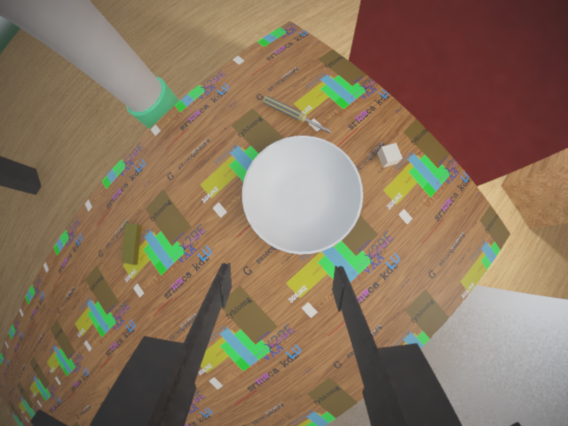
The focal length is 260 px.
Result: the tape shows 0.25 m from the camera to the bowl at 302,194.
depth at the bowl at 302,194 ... 0.25 m
